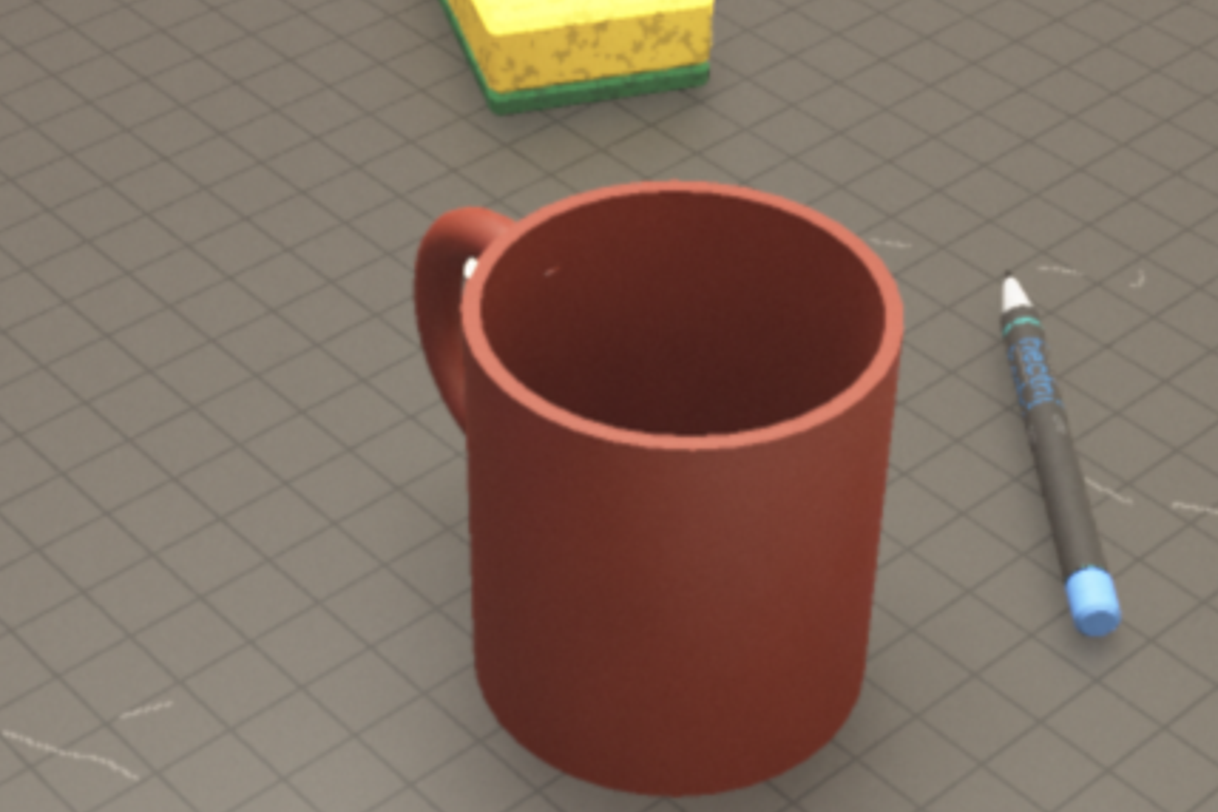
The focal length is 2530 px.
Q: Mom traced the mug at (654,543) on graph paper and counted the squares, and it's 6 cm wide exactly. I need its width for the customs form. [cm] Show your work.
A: Physical size = 6.0 cm (from the question)
There's nothing to calculate: the width is 6.0 cm.
